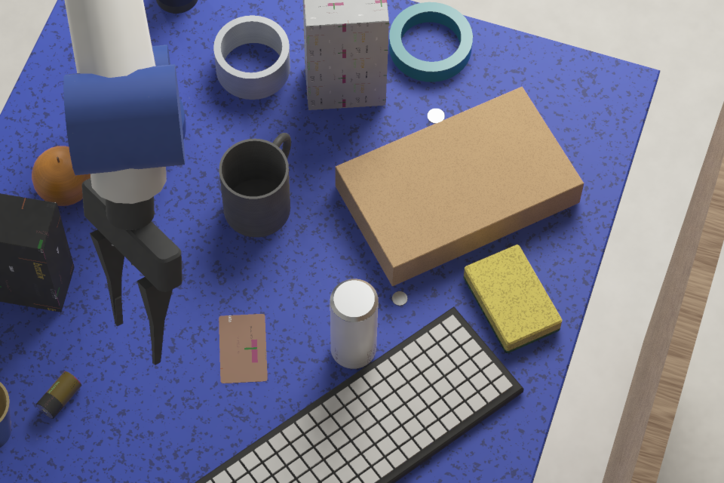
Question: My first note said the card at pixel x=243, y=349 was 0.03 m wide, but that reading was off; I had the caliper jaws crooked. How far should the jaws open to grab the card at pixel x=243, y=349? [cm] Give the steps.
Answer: Distance ≈ 219.5 cm
Edge pixels: (220, 349), (266, 347)
Apparent size = √((266 - 220)² + (349 - 347)²) = 46 px
Focal length ≈ 1890 px
Real size = distance · apparent size / focal length = 219.5 · 46 / 1890 = 5.3 cm
